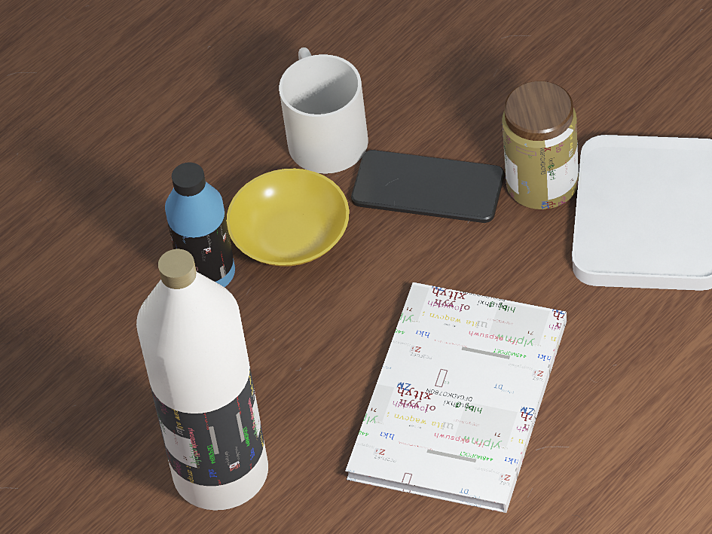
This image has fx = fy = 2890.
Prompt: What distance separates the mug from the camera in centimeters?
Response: 289cm

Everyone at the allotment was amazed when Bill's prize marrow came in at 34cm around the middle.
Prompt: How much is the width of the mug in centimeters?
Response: 8cm

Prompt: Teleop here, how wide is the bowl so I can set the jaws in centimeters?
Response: 12cm

